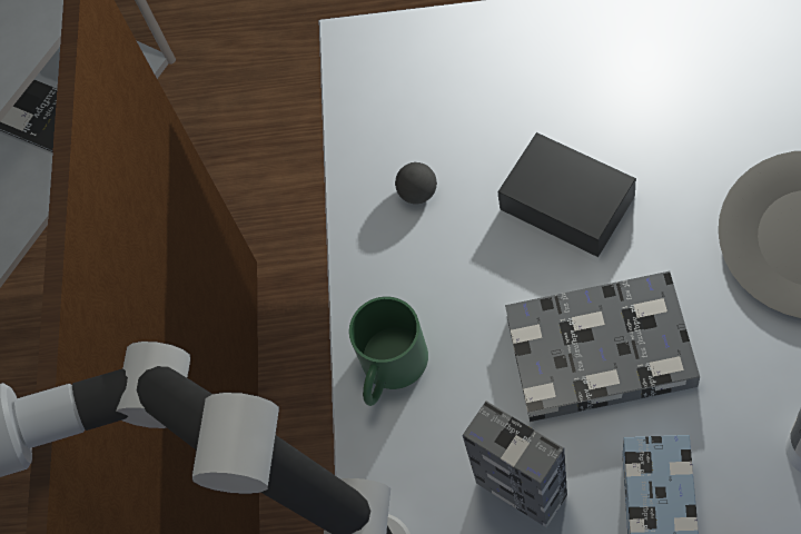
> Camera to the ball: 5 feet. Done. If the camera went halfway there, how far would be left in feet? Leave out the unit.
2.5
